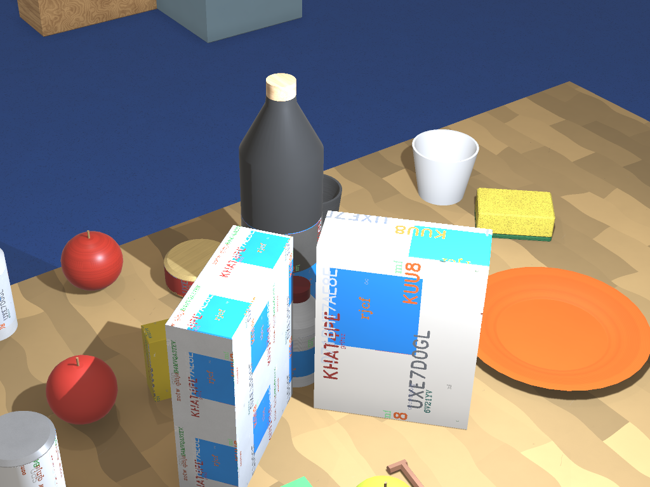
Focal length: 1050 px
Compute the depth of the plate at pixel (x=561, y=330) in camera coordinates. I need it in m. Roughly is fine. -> 1.21 metres
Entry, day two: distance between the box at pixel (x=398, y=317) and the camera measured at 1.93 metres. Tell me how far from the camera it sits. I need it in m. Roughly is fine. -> 1.93 metres
